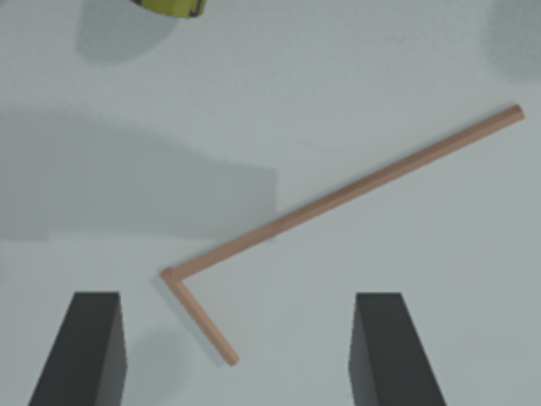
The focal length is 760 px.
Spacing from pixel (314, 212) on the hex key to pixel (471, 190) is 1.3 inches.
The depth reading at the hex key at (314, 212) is 6.3 inches.
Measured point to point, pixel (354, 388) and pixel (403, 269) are 1.9 inches apart.
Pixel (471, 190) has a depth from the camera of 6.3 inches.
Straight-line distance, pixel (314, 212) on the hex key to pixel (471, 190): 1.3 inches.
